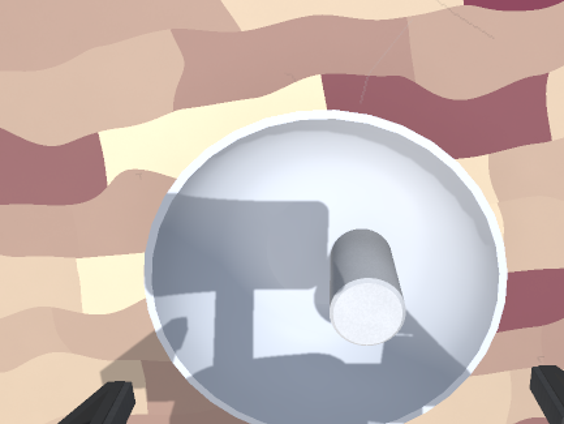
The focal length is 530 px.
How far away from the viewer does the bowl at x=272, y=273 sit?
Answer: about 23.9 cm
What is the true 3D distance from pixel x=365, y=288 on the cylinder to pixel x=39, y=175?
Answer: about 15.1 cm
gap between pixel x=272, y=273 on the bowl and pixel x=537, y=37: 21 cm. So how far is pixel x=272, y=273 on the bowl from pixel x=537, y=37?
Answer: 21 cm
